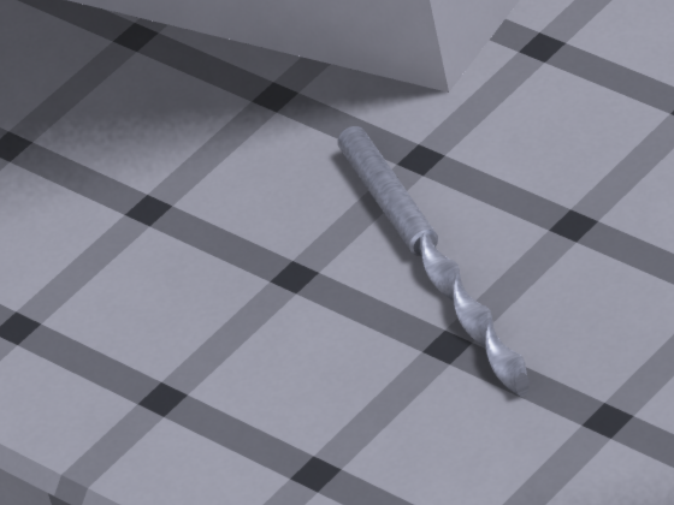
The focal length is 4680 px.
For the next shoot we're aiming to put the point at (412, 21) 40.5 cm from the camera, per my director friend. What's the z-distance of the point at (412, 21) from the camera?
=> about 61 cm
